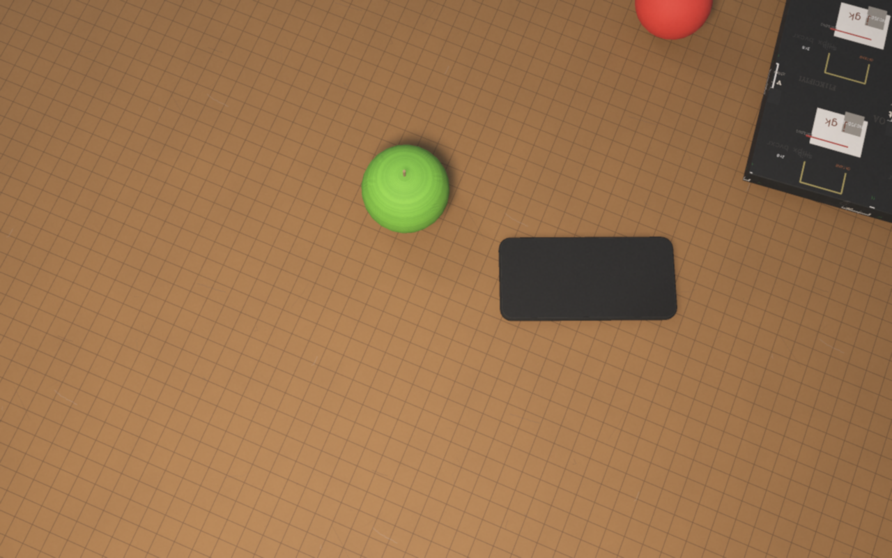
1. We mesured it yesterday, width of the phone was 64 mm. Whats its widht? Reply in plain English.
The physical width of the phone comes out to 64 mm.
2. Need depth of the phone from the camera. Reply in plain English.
The distance from the camera to the phone is 735 mm.
